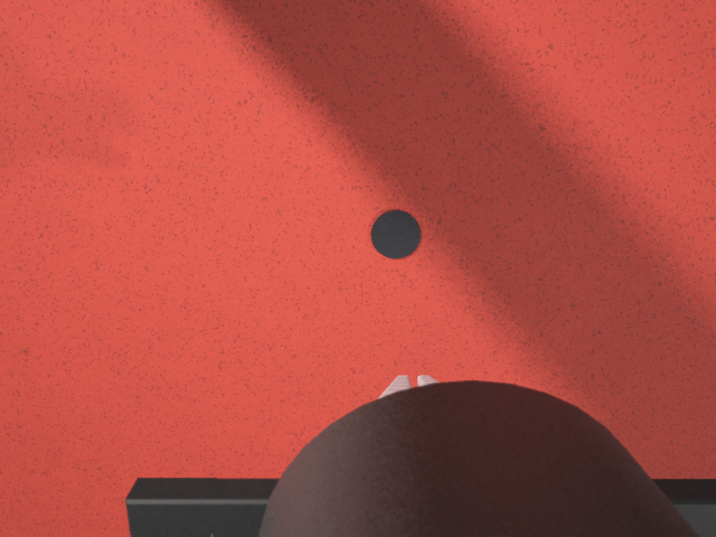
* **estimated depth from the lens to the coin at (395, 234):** 0.238 metres
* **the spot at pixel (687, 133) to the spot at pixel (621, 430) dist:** 0.155 metres
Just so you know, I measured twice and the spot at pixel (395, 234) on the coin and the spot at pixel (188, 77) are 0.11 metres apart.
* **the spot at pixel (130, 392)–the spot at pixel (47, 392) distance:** 0.043 metres
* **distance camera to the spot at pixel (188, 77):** 0.209 metres
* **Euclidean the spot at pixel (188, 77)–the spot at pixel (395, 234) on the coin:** 0.11 metres
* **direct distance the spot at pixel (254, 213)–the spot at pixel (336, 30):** 0.084 metres
